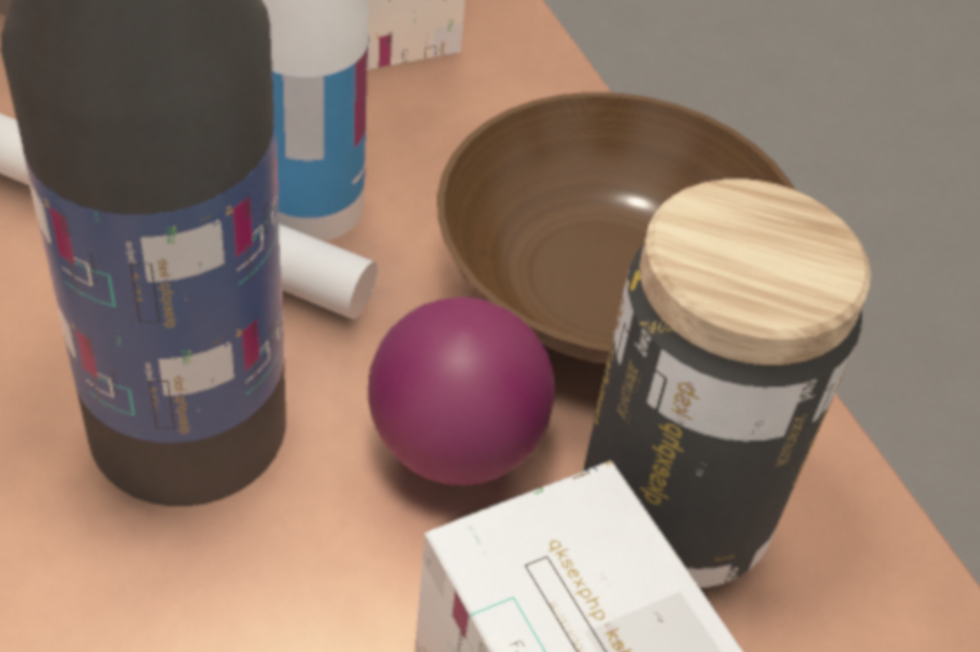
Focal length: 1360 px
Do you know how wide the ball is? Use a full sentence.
The physical width of the ball comes out to 2.5 in.
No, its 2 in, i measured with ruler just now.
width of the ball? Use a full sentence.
The true width of the ball is 2 in.
